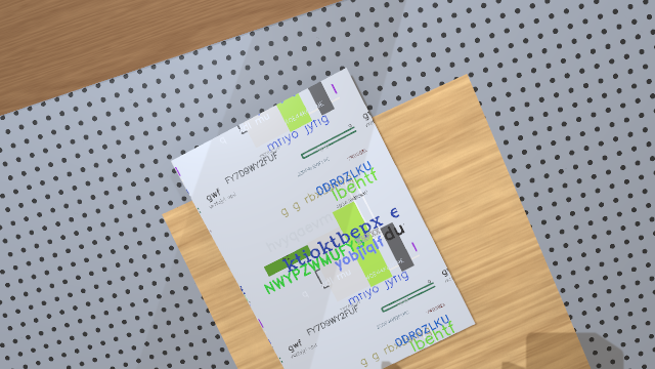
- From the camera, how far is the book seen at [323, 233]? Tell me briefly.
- 30 cm from the camera.
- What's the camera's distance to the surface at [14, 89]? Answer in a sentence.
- Its depth is about 116 cm.
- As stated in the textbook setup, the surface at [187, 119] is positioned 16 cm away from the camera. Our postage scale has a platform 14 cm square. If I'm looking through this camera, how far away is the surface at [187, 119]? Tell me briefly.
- 16 cm, as you mentioned.
